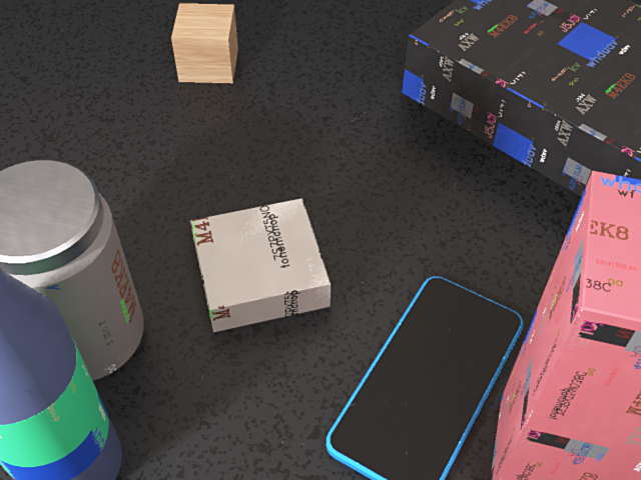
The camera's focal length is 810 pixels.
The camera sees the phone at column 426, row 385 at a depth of 49.9 cm.
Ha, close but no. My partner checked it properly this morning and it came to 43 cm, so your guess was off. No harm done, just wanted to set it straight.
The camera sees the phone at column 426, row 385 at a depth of 43 cm.
